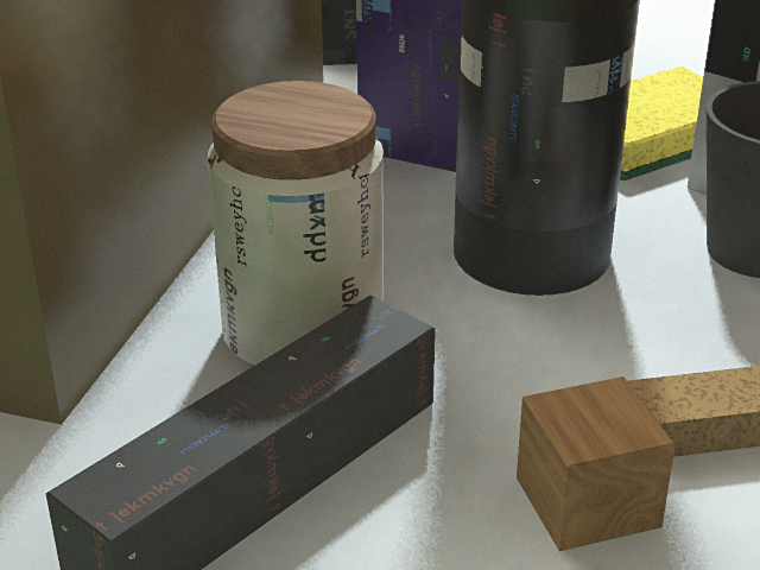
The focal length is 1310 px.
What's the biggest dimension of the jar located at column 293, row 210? 120 mm.
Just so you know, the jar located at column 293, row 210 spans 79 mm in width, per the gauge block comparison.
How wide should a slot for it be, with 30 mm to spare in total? 109 mm.
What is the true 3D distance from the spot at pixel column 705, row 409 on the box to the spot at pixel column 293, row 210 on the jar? 205 mm.
